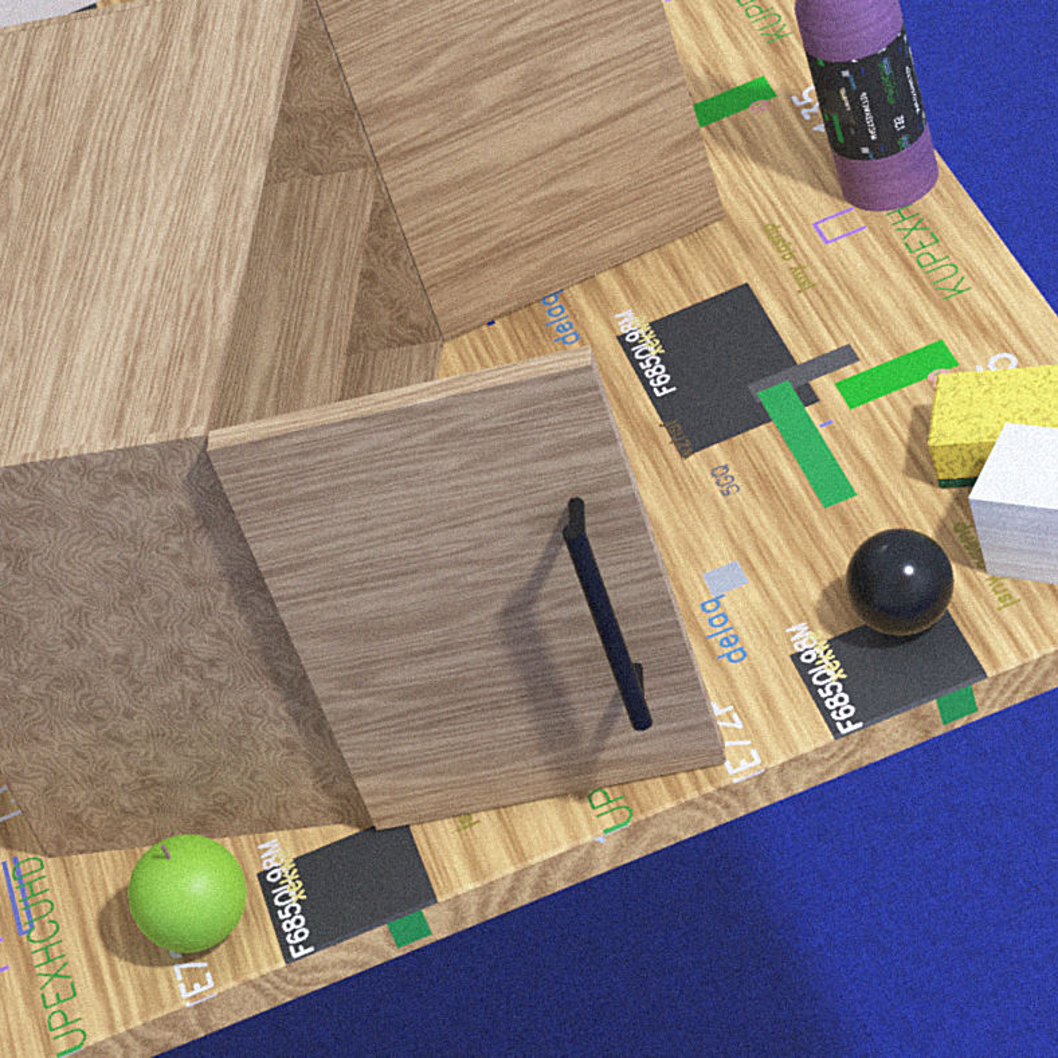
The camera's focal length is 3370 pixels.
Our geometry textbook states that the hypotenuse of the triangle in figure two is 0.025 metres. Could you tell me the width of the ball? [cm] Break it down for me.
Depth ≈ 176.2 cm
Edge pixels: (861, 544), (937, 620)
Apparent size = √((937 - 861)² + (620 - 544)²) = 107 px
Physical size = depth · apparent size / focal length = 176.2 · 107 / 3370 = 5.6 cm
